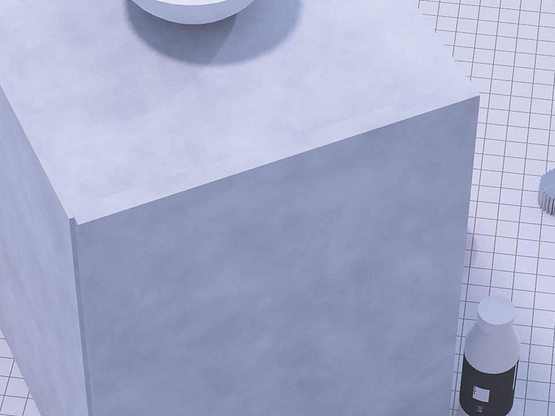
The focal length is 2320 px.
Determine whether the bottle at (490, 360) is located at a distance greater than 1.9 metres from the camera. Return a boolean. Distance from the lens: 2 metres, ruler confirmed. true
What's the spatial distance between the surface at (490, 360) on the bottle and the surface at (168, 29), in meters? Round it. 0.4 metres
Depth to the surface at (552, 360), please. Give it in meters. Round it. 2.1 metres
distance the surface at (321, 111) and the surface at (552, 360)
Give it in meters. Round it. 0.5 metres
